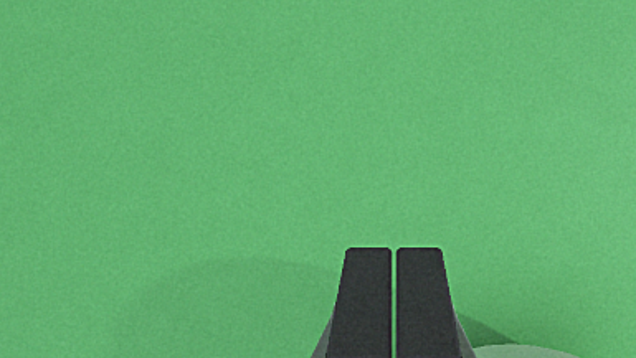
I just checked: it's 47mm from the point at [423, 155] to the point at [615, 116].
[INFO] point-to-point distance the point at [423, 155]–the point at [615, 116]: 47mm
